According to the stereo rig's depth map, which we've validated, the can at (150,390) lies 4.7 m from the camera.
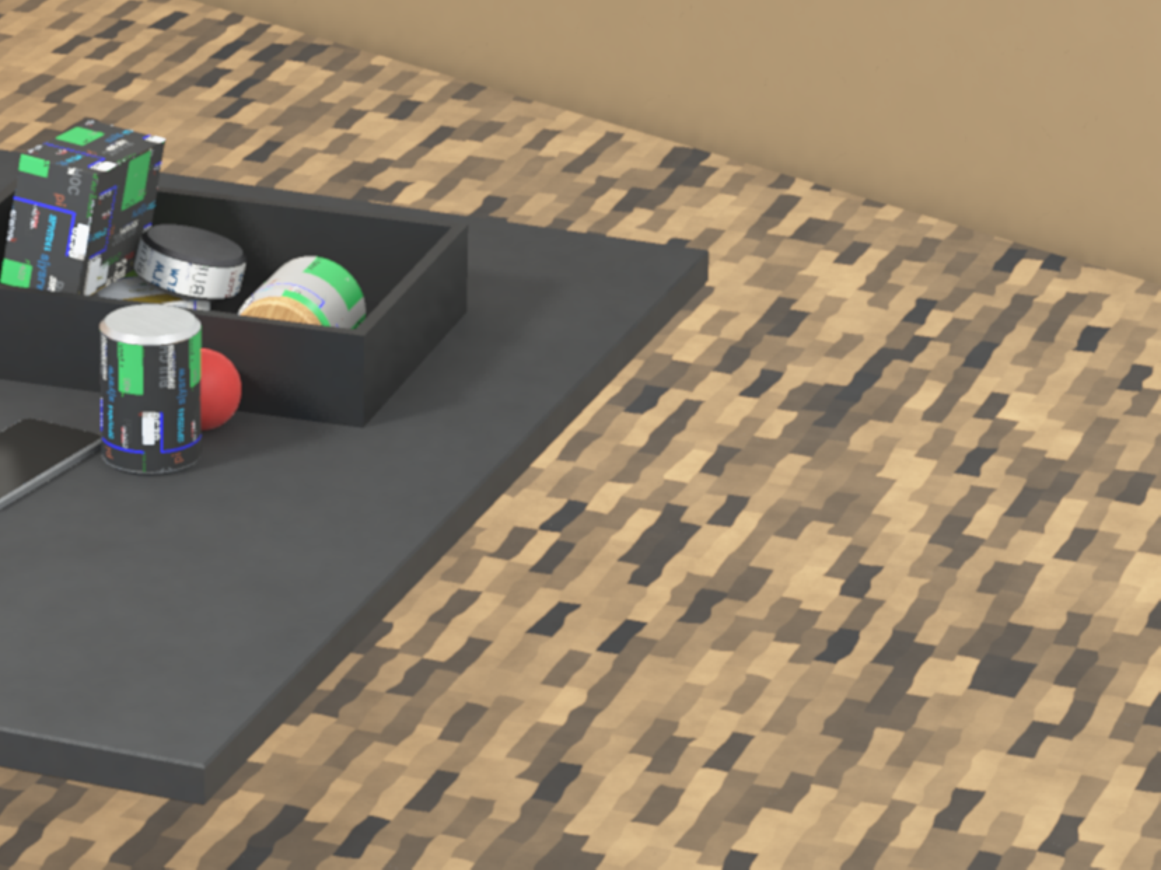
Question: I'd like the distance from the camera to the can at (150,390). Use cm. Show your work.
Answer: Distance from the camera ~ 470.0 cm (from the question)
So the depth is 470.0 cm.
